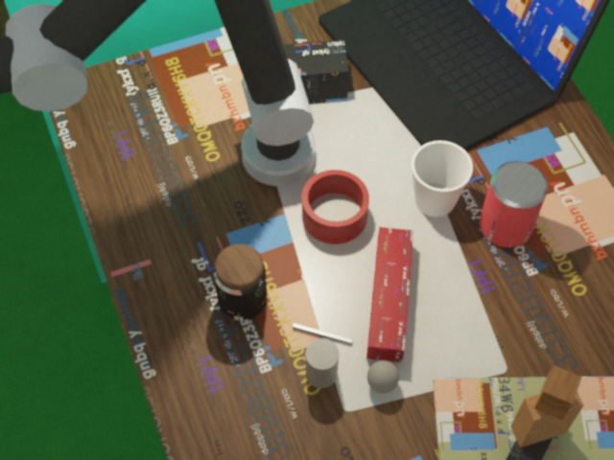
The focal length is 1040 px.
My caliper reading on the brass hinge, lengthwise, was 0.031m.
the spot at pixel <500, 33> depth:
1.609m
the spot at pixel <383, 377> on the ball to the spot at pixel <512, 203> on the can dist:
0.281m
